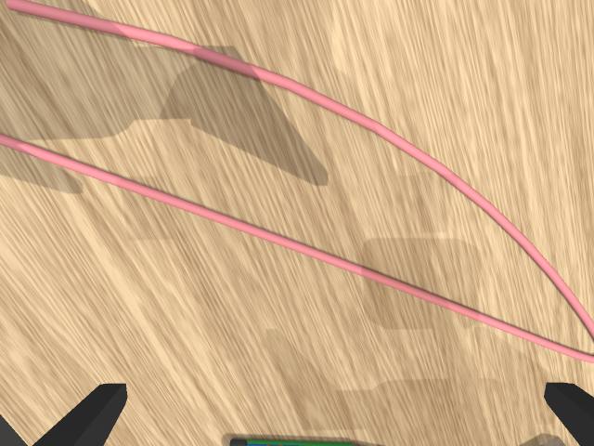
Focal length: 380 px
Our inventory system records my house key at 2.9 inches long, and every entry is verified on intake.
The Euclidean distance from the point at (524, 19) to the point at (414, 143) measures 2.8 inches.
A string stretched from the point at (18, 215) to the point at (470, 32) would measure 9.1 inches.
